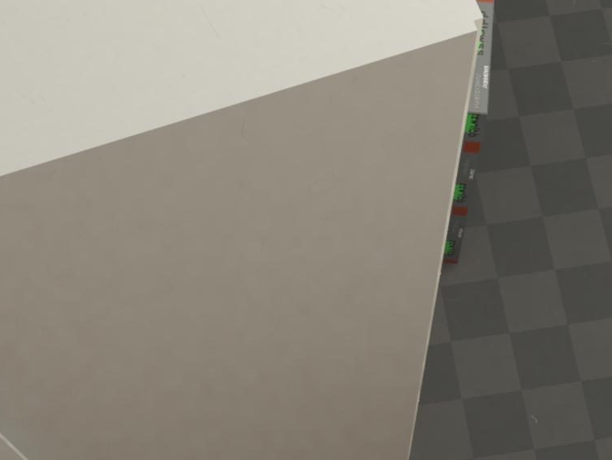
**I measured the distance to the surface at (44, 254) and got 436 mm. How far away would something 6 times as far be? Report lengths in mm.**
That would be 2616 mm.

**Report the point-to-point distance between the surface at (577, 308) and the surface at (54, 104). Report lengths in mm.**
I get 790 mm.

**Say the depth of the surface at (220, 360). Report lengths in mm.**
It's 596 mm away.

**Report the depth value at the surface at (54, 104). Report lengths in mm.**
389 mm from the camera.

